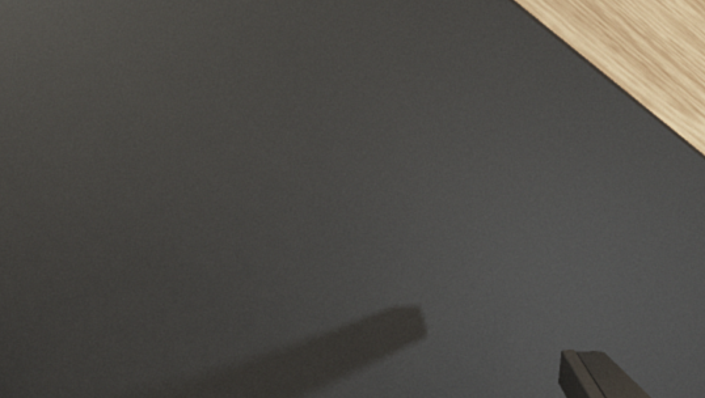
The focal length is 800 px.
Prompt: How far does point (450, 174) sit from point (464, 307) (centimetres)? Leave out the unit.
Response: 2.8

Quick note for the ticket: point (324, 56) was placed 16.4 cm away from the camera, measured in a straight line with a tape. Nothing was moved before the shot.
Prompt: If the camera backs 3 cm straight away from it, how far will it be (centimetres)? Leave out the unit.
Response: 19.4

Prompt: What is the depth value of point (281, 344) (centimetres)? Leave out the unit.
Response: 16

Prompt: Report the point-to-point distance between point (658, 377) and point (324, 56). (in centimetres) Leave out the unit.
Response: 10.3

